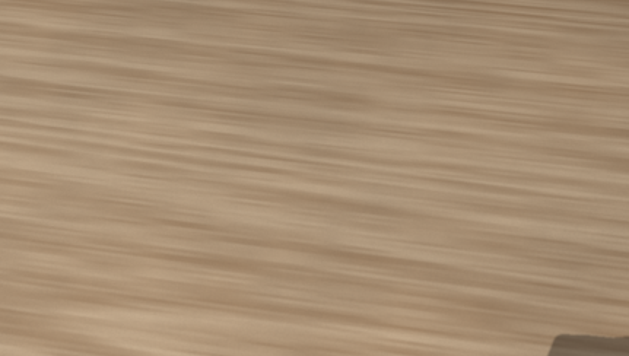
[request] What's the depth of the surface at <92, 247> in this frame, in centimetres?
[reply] approx. 35 cm
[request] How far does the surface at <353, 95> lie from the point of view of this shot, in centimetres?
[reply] approx. 38.3 cm
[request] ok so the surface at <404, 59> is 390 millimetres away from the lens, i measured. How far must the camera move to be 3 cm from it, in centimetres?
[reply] 36 cm
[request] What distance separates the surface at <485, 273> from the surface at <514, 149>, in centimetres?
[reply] approx. 5.6 cm
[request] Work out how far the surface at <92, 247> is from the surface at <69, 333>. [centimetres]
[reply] approx. 3.5 cm
